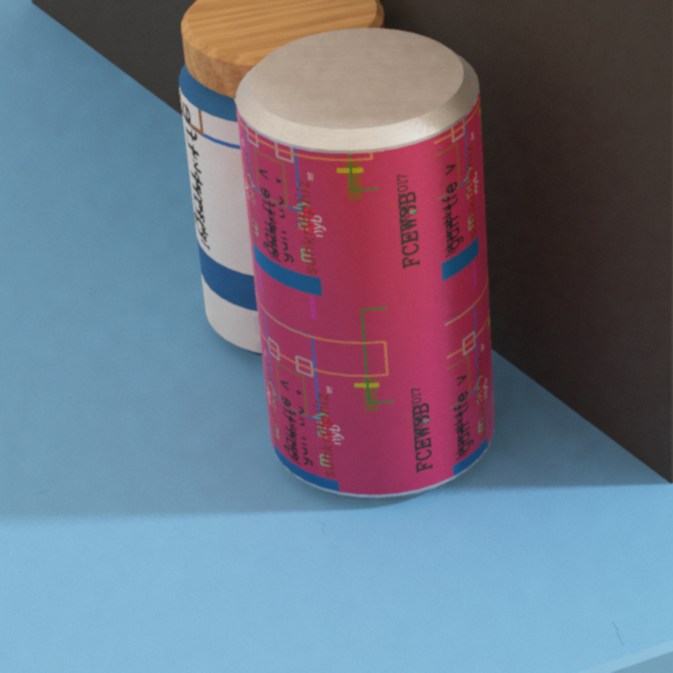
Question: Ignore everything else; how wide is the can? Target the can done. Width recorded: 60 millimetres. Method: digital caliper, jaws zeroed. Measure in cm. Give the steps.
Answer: Physical size = 6.0 cm (from the question)
Answer: 6.0 cm
